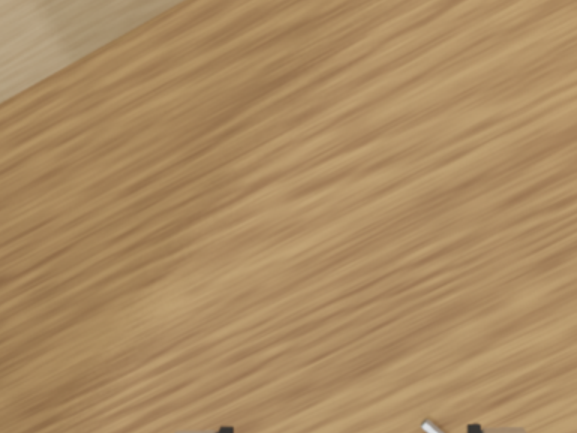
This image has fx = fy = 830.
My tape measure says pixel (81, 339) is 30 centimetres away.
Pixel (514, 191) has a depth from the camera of 26 centimetres.
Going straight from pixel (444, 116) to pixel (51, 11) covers 76 centimetres.
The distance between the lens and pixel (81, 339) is 30 centimetres.
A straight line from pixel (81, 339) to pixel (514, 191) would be 16 centimetres long.
